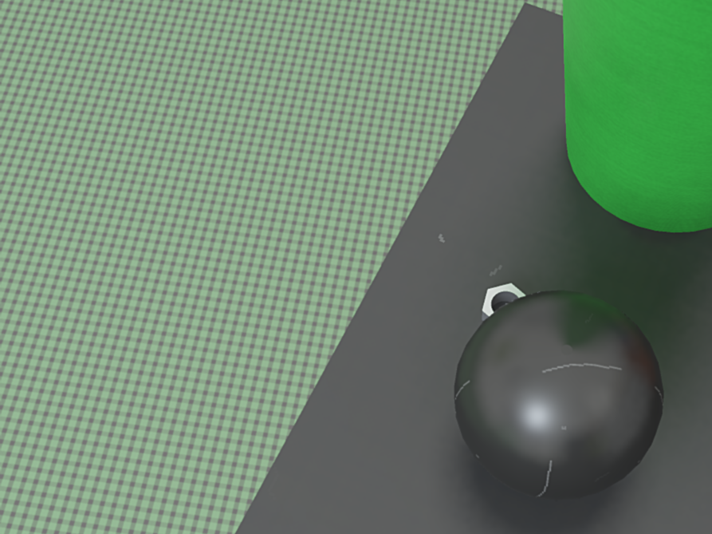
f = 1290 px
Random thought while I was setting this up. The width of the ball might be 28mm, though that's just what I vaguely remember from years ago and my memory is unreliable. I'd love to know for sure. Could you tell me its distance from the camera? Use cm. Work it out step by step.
Actual size ≈ 4.1 cm
Opposite edges: (470, 339), (646, 451)
Apparent size = √((646 - 470)² + (451 - 339)²) = 209 px
Distance = focal length · actual size / apparent size = 1290 · 4.1 / 209 = 25.3 cm
